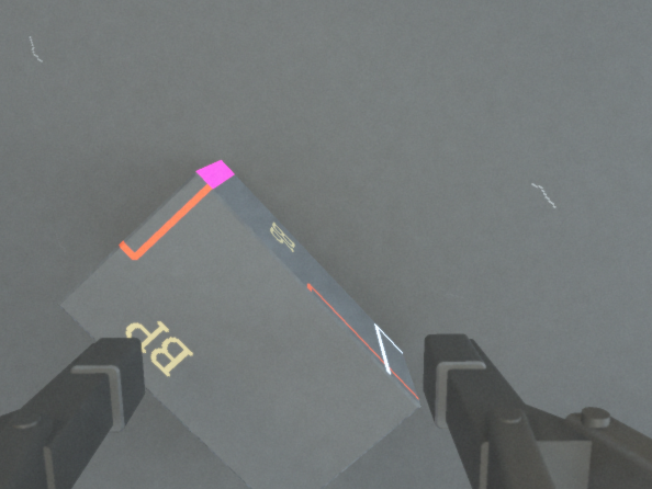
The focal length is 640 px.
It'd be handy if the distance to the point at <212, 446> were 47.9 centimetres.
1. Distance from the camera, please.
The depth at the point at <212, 446> is 17.7 centimetres.
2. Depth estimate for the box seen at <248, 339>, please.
The depth at the box seen at <248, 339> is 17.1 centimetres.
